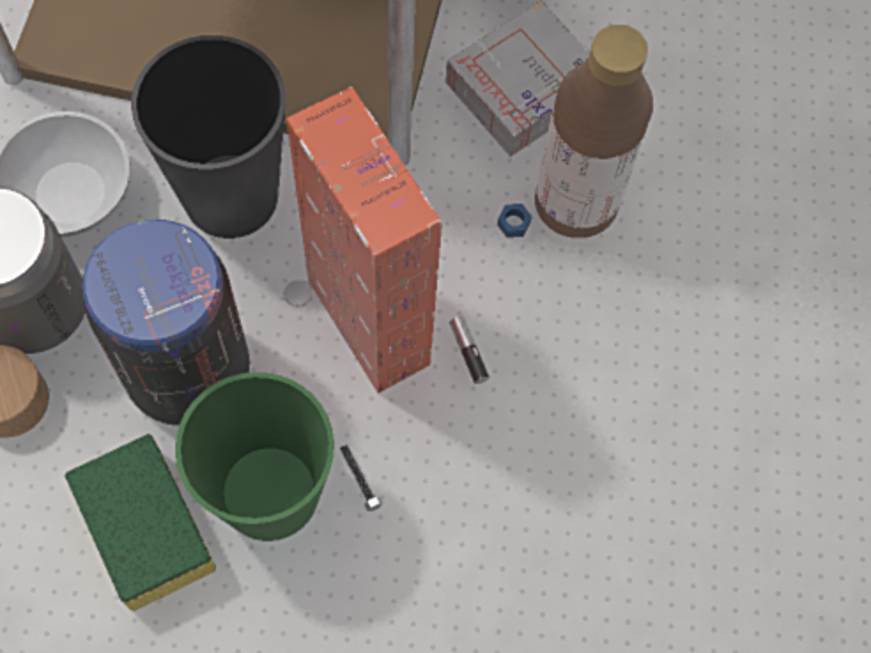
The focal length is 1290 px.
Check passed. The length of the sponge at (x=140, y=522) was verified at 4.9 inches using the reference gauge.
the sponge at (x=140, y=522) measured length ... 4.9 inches
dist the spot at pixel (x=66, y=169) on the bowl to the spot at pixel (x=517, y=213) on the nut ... 16 inches
